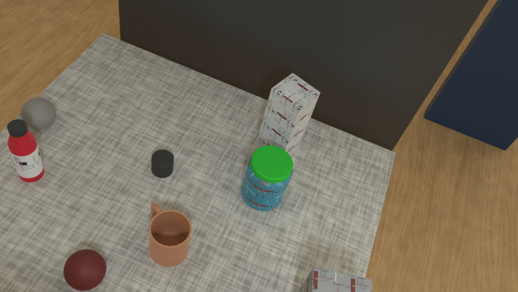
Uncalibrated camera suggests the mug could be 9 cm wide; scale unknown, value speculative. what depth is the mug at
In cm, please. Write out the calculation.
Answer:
Actual span ≈ 7.3 cm
Edge pixels: (149, 234), (190, 237)
Apparent span = sqrt((190 - 149)^2 + (237 - 234)^2) = 41 px
Focal length ≈ 480 px
Distance = focal length * actual span / apparent span = 480 * 7.3 / 41 = 85.5 cm
